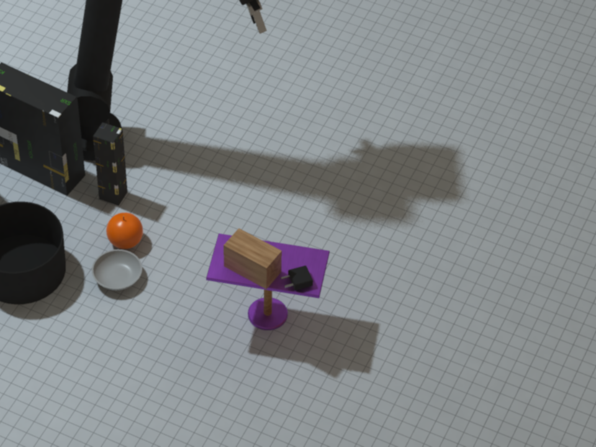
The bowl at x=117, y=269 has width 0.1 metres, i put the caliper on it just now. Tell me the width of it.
0.1 metres.

